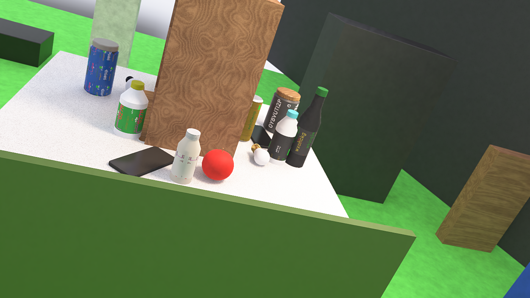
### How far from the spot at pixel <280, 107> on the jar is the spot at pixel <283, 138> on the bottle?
~8.4 inches

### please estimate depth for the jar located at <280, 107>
~52.6 inches

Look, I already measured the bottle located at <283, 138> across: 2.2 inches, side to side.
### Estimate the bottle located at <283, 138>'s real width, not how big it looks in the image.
2.2 inches

